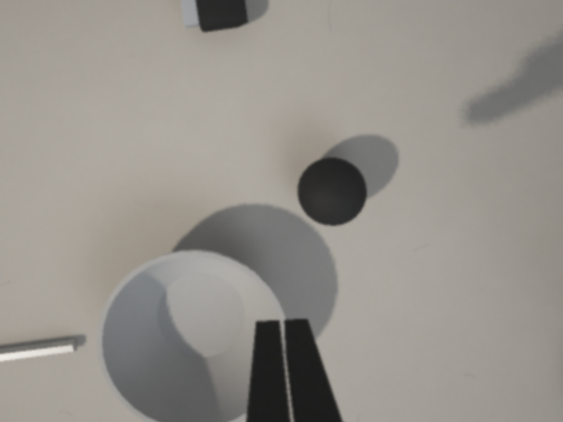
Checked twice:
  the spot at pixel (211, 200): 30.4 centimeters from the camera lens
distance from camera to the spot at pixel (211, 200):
30.4 centimeters
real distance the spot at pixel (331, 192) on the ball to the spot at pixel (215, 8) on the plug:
14.6 centimeters
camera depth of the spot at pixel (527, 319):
34.2 centimeters
